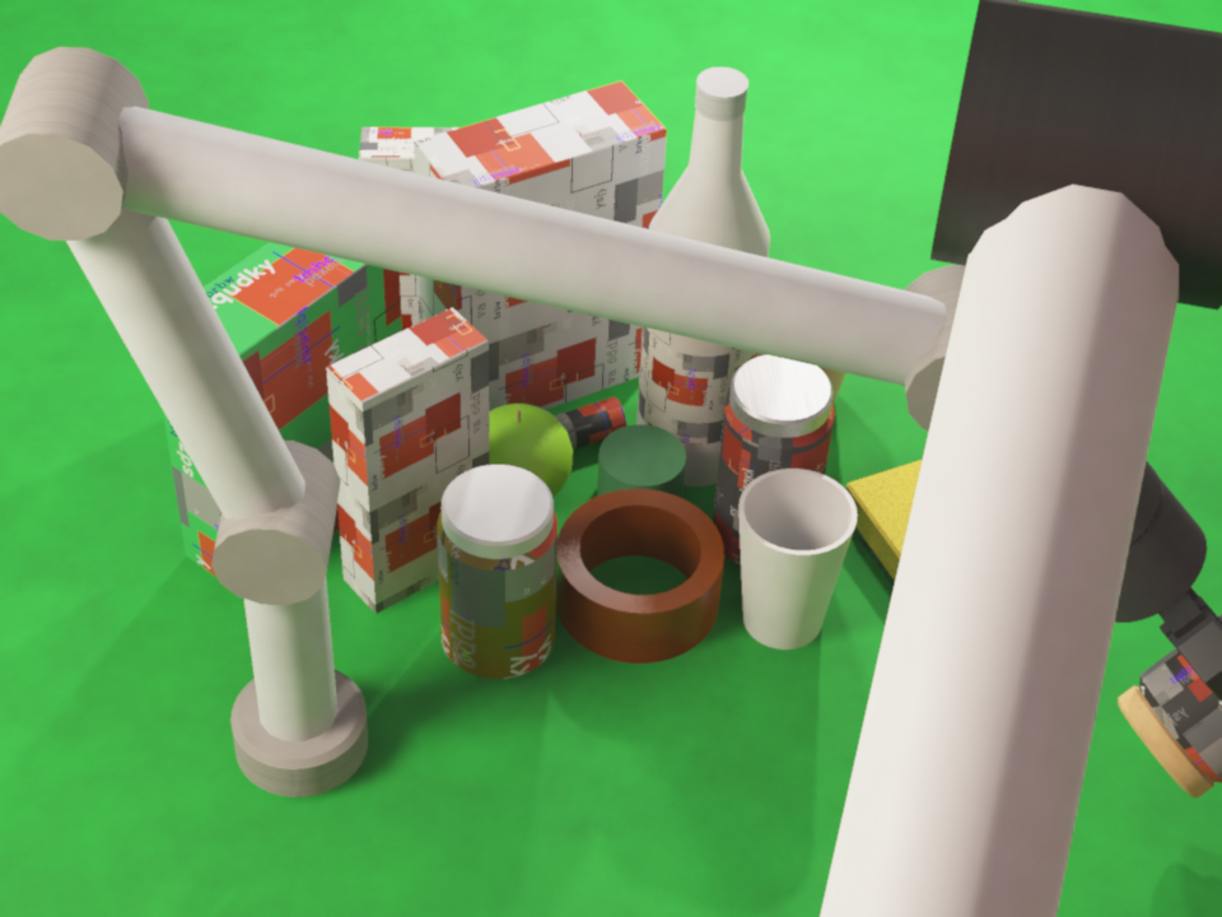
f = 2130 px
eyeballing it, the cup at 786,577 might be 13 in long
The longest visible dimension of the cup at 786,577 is 4.5 in.
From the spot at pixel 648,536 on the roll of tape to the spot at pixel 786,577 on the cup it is 5 in.
